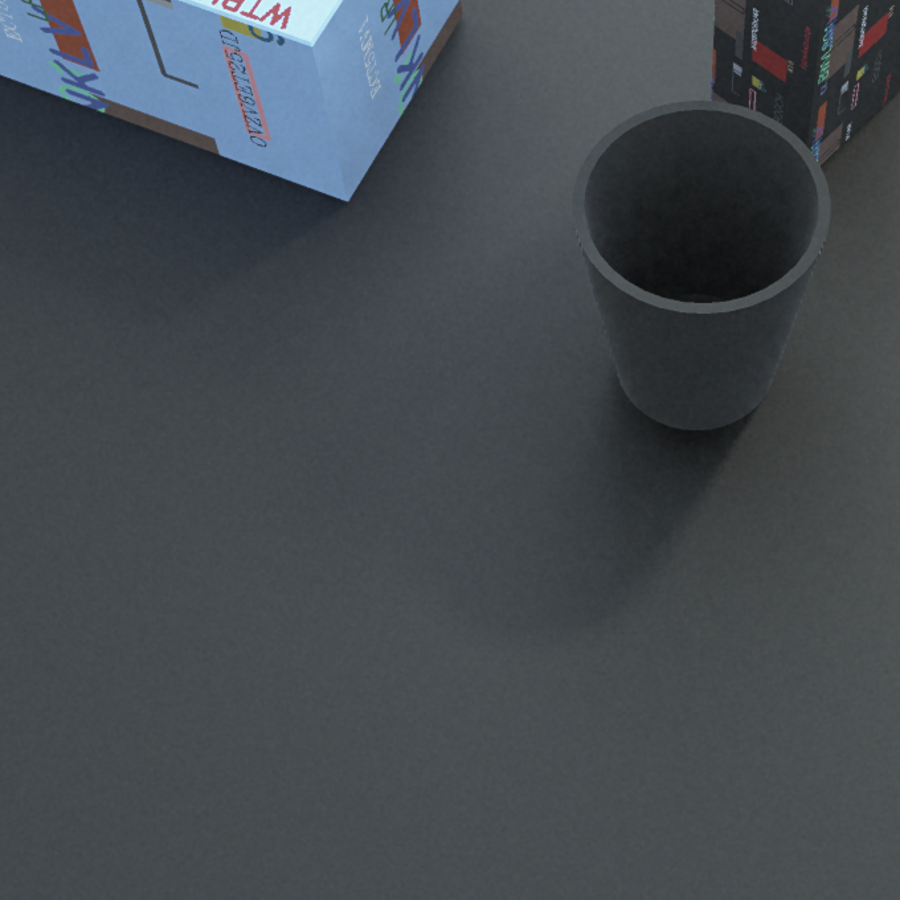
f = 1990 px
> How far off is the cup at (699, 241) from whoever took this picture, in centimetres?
55.6 cm
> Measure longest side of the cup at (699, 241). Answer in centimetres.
8.9 cm
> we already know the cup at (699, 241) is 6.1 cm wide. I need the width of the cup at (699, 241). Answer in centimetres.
6.1 cm
